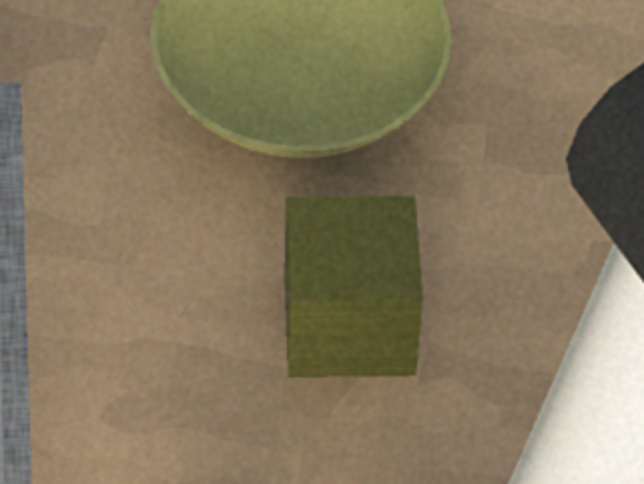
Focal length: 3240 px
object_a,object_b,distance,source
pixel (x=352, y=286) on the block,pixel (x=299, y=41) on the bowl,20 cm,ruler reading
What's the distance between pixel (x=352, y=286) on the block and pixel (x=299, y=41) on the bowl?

20 cm.

